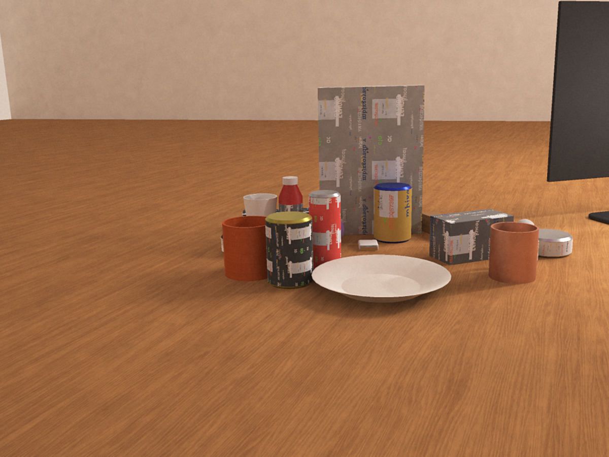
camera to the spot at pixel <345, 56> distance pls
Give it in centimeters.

451.1 centimeters.

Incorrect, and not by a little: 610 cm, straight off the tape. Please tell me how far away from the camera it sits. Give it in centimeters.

610 centimeters.

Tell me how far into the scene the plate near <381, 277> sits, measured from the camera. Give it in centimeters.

138.1 centimeters.

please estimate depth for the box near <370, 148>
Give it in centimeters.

171.7 centimeters.

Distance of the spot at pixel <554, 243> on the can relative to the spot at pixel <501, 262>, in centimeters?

23.6 centimeters.

